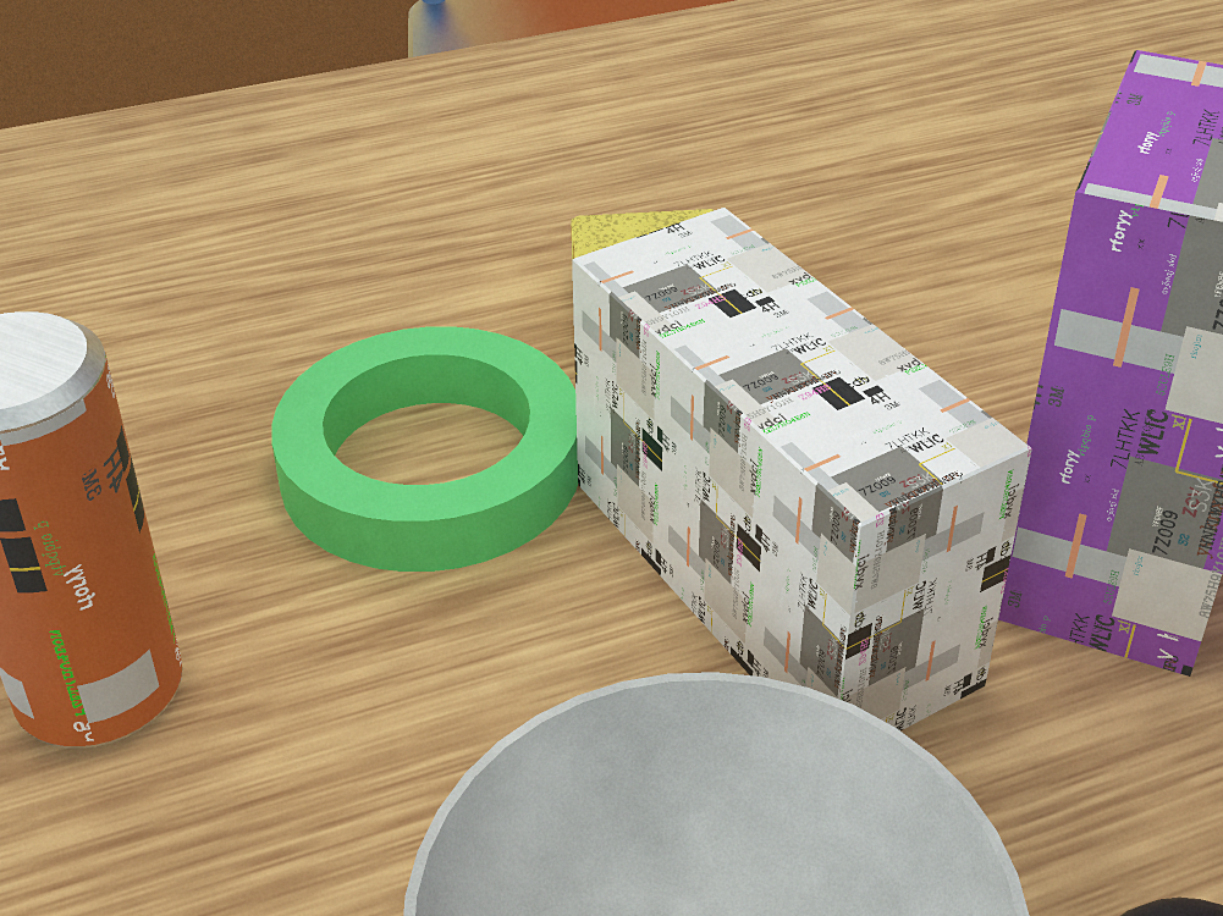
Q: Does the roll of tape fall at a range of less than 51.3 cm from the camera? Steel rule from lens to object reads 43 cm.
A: Yes.
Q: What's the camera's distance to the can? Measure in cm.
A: 34.5
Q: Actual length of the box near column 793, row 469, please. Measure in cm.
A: 13.6
